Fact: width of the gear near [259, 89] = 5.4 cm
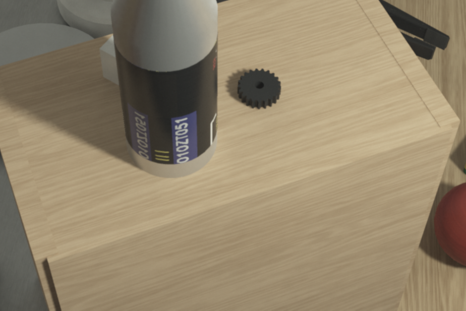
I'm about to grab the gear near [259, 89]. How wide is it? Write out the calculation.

Real size ≈ 5.4 cm, as given
No estimate is needed, so the answer is 5.4 cm.
